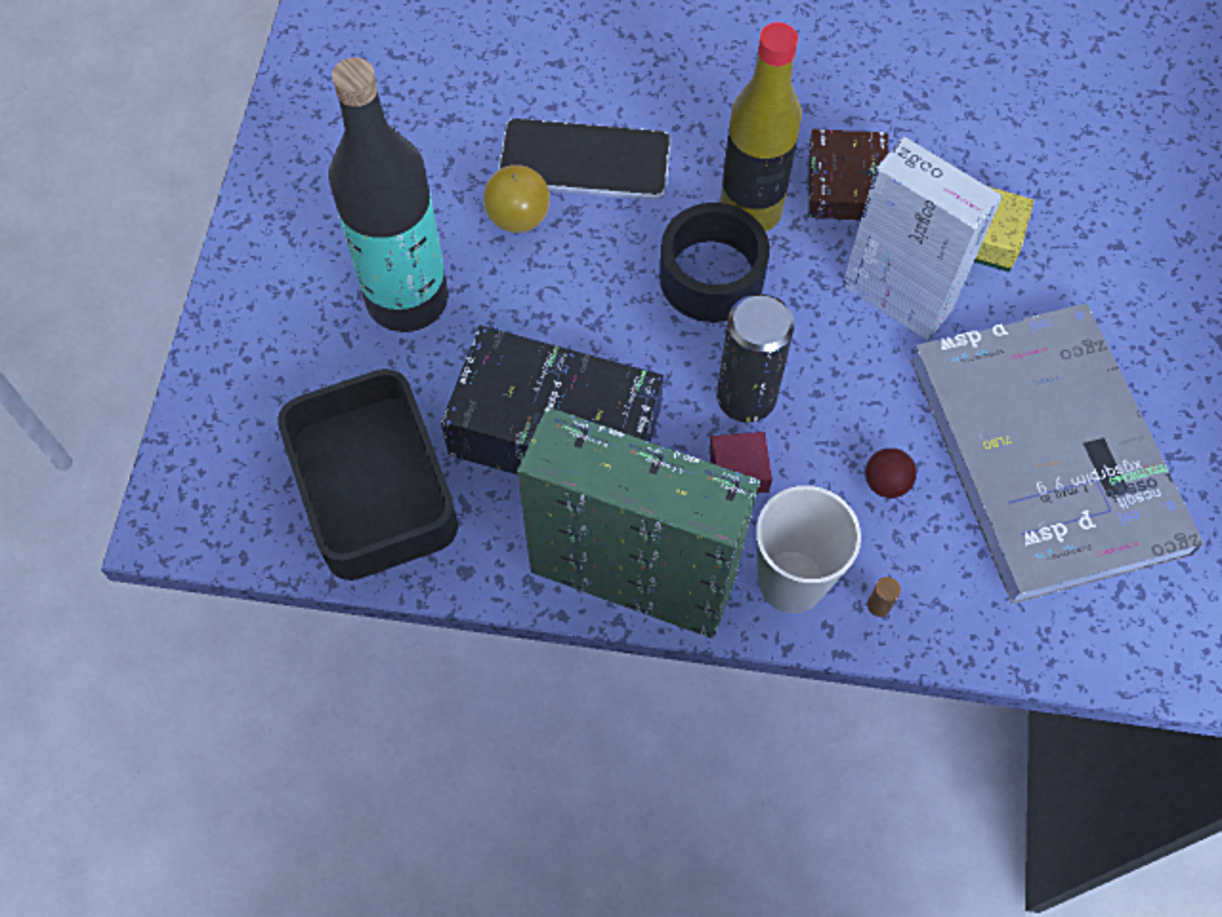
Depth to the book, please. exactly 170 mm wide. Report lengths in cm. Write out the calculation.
True size ≈ 17.0 cm (your figure)
Edge pixels: (963, 488), (1141, 413)
Size in pixels = √((1141 - 963)² + (488 - 413)²) = 193 px
Focal length ≈ 1410 px
Distance from the camera = focal length × true size / size in pixels = 1410 × 17.0 / 193 = 124.2 cm
